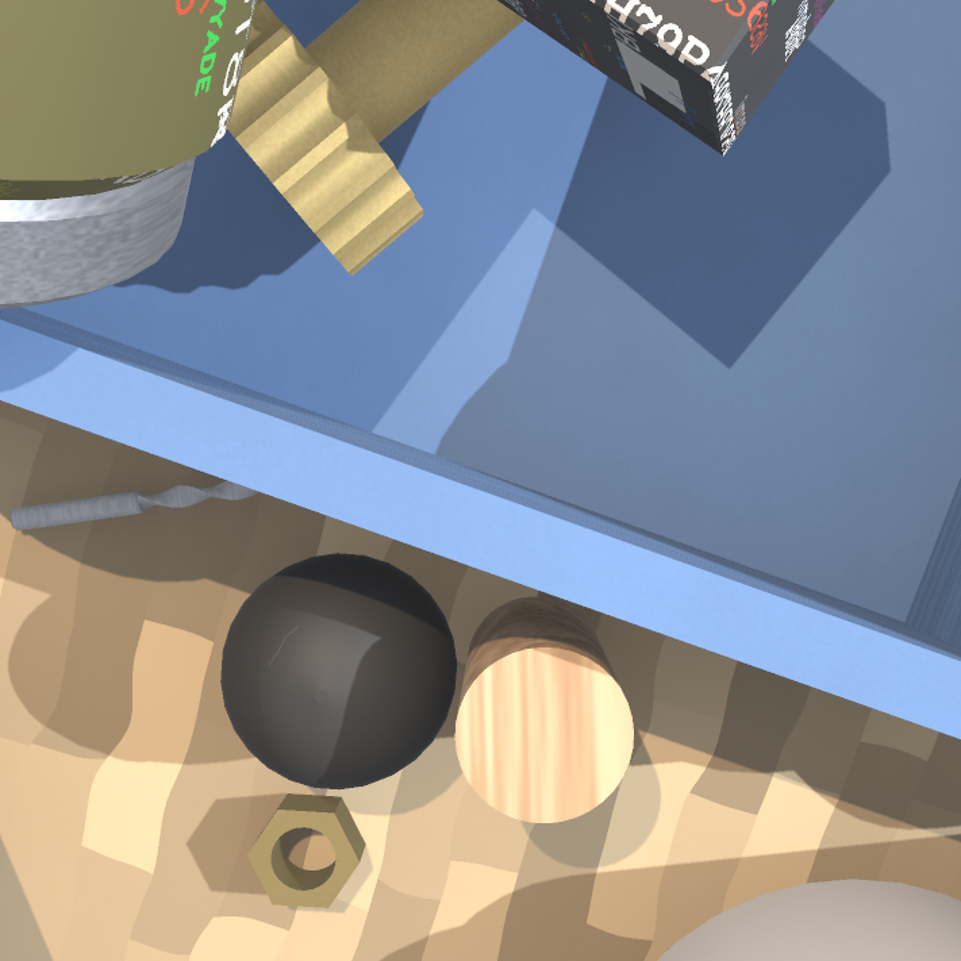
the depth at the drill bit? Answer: 8.6 inches
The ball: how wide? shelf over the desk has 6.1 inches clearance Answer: 1.6 inches
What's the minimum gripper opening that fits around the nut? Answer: 0.7 inches
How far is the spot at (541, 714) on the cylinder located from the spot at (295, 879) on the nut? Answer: 3.3 inches
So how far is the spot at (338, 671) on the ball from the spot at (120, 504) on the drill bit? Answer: 2.6 inches
